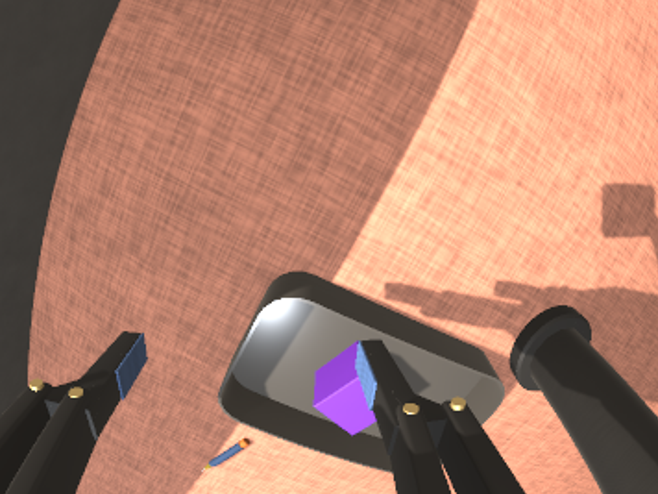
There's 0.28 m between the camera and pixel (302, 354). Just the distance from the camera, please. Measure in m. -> 0.28 m
